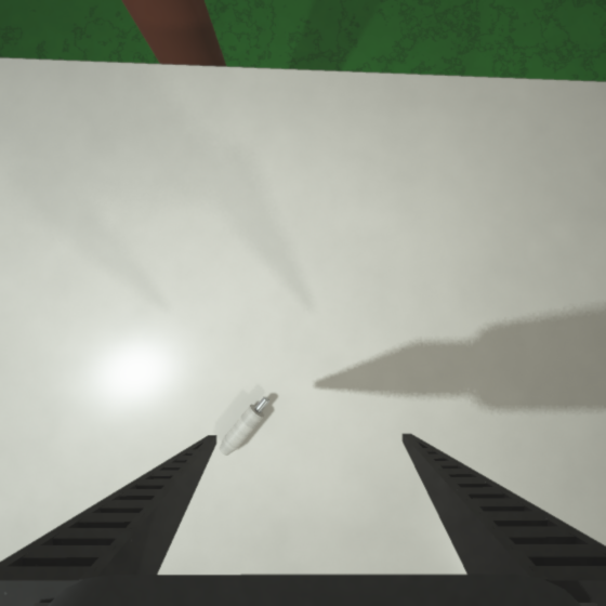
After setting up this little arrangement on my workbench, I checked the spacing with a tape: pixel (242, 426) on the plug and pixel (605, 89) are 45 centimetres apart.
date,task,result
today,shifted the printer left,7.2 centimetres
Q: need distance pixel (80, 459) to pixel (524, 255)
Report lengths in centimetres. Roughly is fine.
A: 45
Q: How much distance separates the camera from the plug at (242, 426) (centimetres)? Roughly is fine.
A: 26
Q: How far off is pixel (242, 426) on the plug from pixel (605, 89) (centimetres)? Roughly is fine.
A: 45
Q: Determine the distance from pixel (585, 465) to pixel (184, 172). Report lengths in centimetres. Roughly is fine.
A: 45
